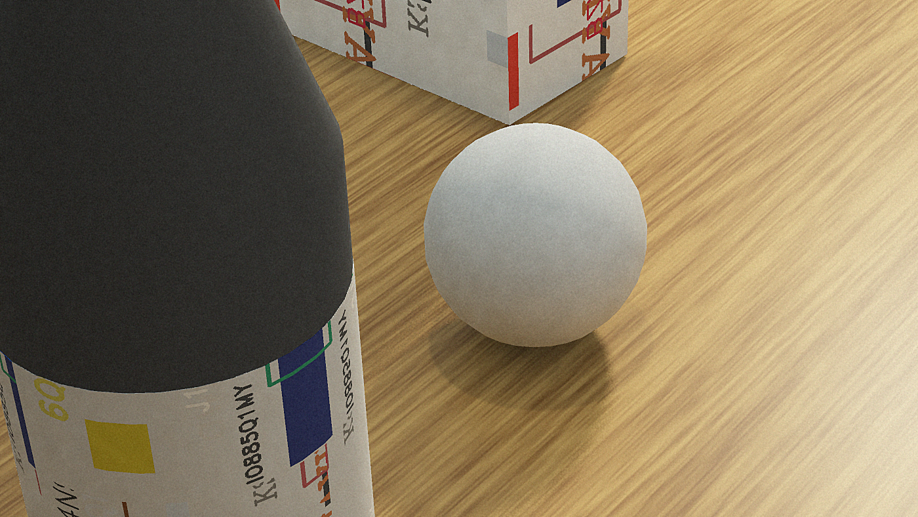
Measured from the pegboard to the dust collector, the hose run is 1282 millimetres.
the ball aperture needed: 55 millimetres
